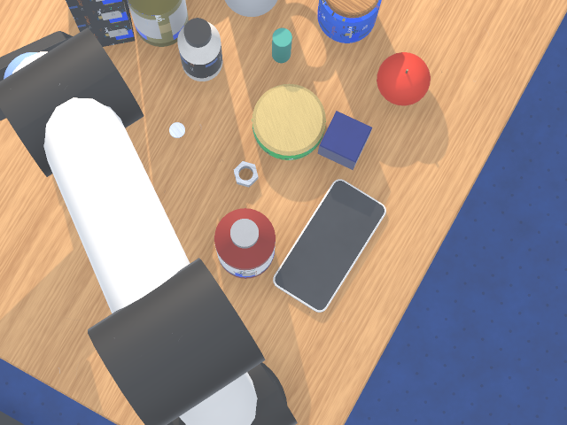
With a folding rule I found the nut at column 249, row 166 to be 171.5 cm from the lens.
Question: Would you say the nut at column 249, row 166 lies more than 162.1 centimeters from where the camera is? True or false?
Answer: True

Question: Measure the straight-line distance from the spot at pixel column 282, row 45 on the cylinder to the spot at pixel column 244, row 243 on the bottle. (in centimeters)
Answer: 29.1

